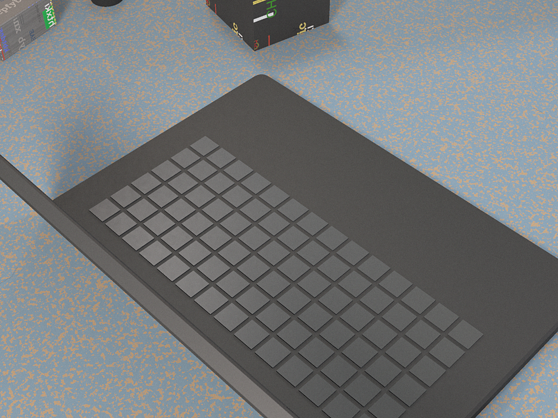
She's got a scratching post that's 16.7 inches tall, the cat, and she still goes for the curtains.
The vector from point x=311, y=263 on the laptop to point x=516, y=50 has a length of 12.4 inches.
